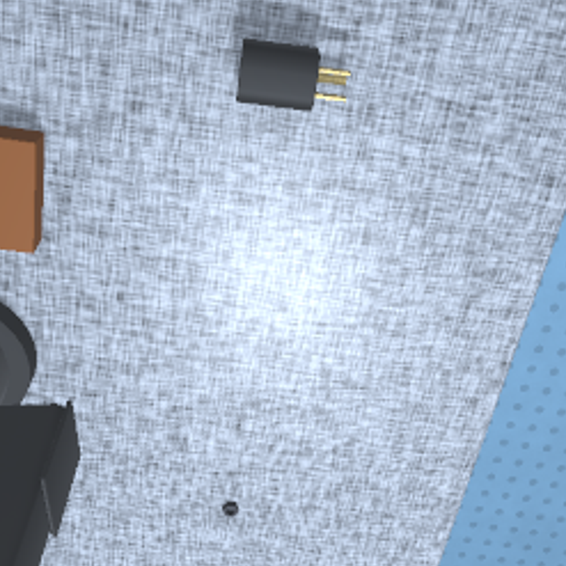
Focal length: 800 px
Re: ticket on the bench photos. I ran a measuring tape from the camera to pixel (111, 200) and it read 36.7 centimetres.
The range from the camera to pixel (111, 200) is 36.7 centimetres.
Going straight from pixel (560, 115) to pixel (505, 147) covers 2.6 centimetres.
